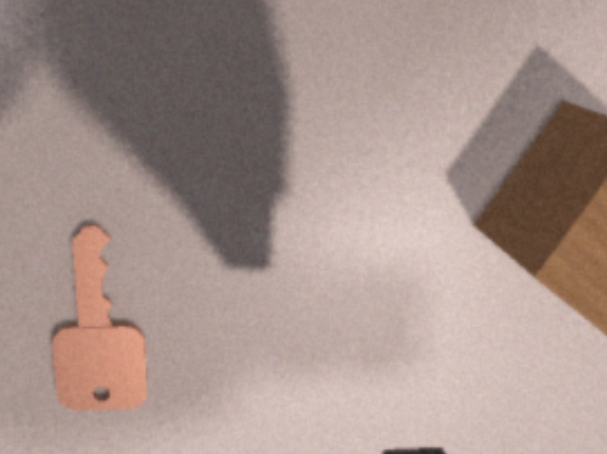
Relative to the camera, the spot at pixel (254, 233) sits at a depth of 0.19 meters.
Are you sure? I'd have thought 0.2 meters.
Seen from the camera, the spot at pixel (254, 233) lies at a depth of 0.19 meters.
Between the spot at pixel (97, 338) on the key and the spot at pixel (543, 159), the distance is 0.11 meters.
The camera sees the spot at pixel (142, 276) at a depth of 0.18 meters.
